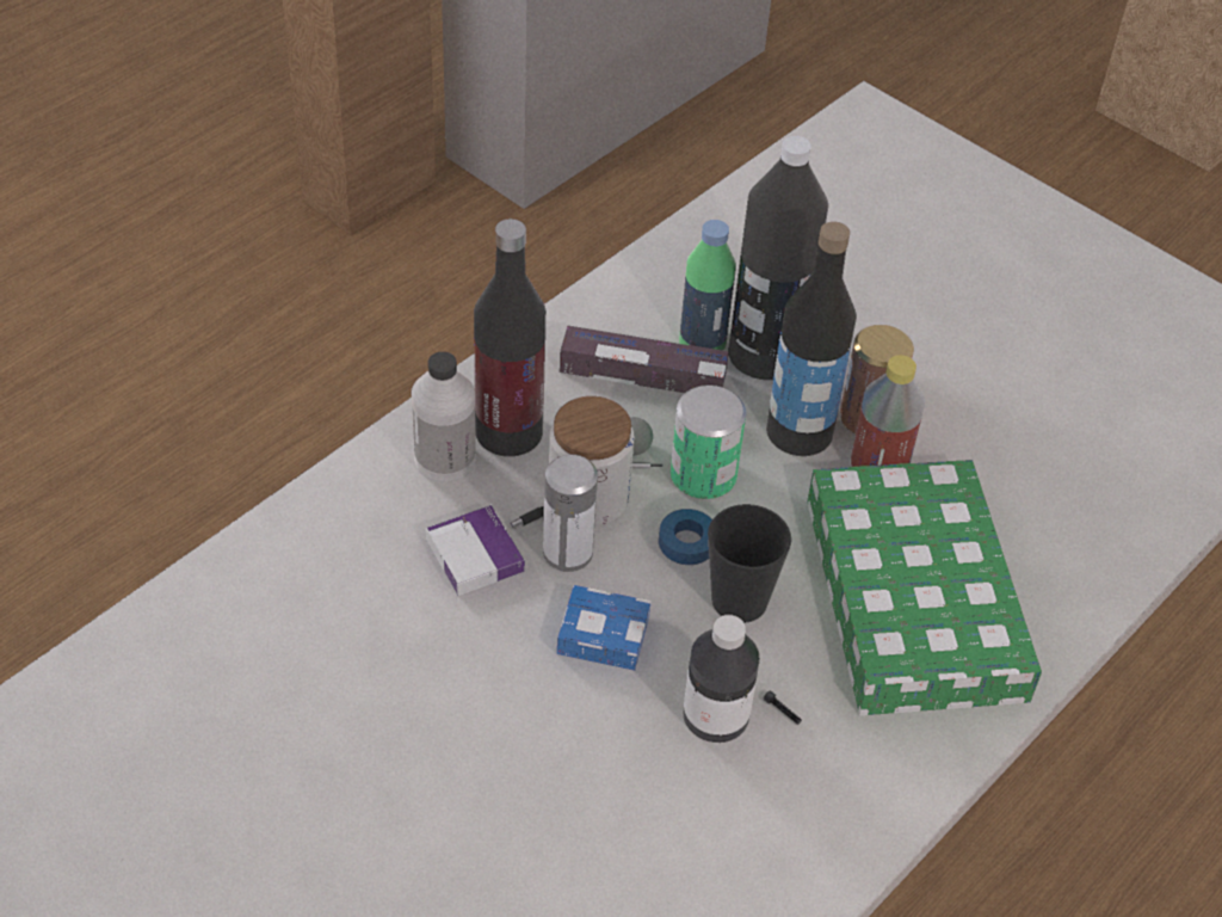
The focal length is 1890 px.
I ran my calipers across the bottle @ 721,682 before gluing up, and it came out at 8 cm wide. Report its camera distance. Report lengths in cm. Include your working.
True size ≈ 8.0 cm (given)
Edges: (687, 673), (754, 684)
Apparent size = √((754 - 687)² + (684 - 673)²) = 68 px
Distance = focal length · true size / apparent size = 1890 · 8.0 / 68 = 222.4 cm
